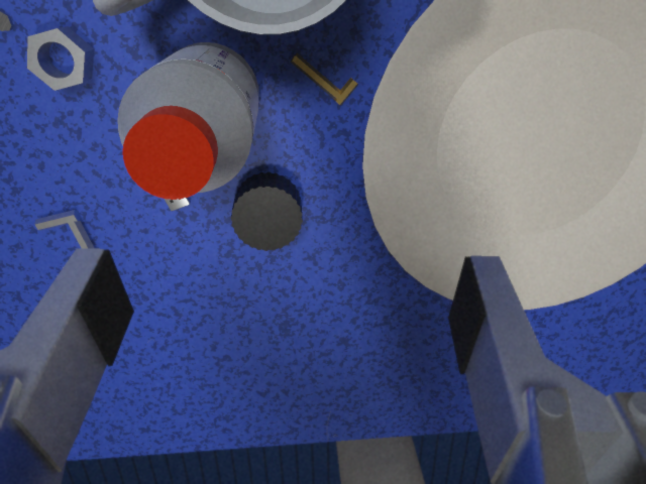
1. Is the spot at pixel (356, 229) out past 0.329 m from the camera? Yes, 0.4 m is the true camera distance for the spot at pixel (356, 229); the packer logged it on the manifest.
Yep.
